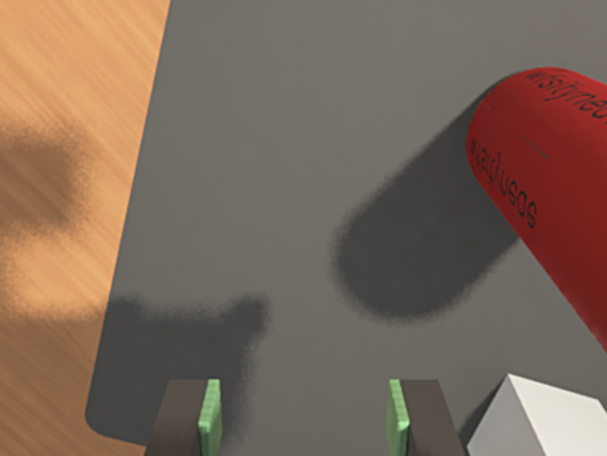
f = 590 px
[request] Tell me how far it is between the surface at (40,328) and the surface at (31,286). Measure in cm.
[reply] 2.1 cm
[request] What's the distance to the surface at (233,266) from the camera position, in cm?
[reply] 25.1 cm
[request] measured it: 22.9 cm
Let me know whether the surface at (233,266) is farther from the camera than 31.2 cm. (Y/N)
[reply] N
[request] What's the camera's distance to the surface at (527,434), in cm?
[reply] 22.2 cm
